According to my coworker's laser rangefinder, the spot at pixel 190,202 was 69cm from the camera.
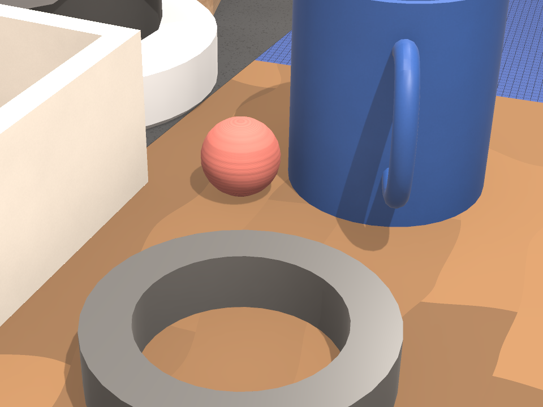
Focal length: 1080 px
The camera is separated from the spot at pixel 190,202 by 69cm.
